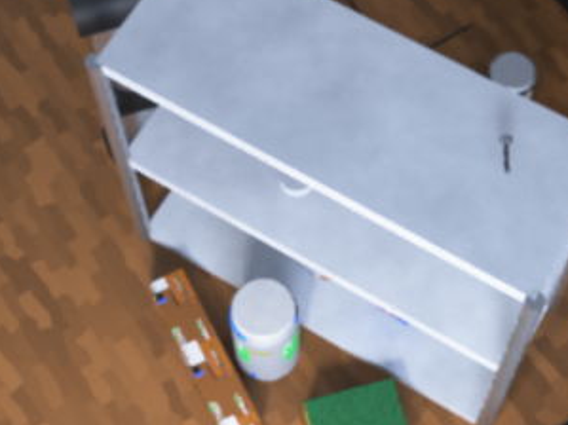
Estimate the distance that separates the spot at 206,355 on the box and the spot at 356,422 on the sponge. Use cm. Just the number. 17.8
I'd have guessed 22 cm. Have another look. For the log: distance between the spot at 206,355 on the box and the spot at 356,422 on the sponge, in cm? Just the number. 17.8
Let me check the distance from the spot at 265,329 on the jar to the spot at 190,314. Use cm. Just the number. 14.9
